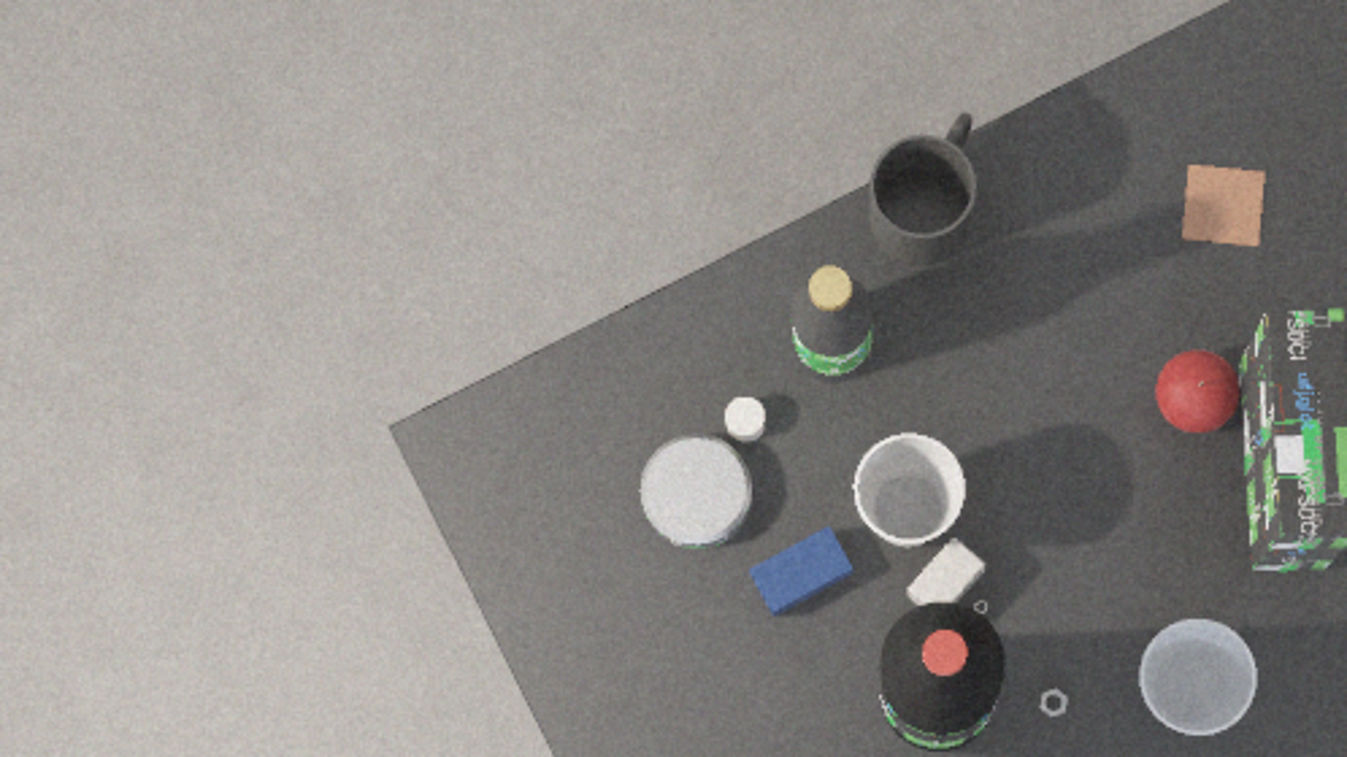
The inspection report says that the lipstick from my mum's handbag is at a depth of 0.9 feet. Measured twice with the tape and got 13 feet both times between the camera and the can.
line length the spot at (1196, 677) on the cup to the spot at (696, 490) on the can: 1.8 feet.
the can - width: 0.4 feet.
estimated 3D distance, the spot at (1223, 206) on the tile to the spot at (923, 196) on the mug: 1 foot.
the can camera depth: 13 feet.
